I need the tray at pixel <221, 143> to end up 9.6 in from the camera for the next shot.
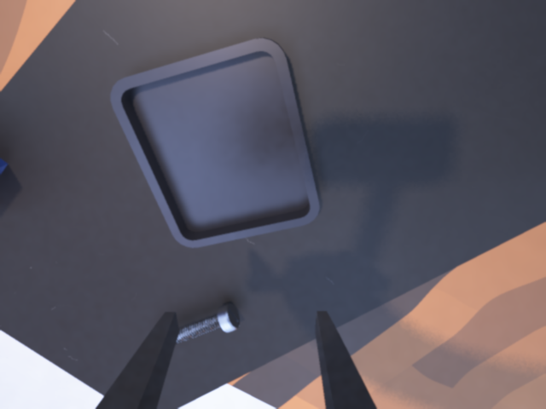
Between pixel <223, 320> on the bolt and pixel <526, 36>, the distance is 9.2 in.
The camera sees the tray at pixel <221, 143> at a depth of 7.3 in.
